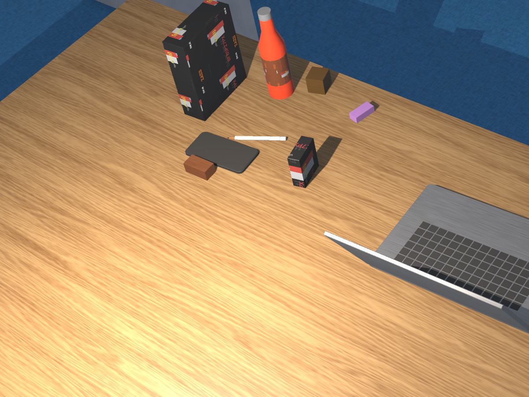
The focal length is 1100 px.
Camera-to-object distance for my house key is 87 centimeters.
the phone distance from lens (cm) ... 244
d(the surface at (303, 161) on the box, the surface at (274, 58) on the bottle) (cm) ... 29
